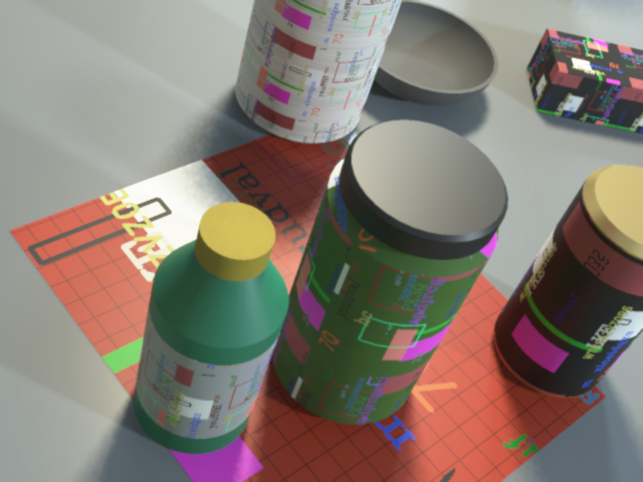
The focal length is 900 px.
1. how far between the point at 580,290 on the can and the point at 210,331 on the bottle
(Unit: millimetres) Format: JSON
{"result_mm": 189}
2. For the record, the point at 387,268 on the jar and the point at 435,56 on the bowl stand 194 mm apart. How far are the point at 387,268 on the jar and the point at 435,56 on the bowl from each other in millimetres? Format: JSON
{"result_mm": 194}
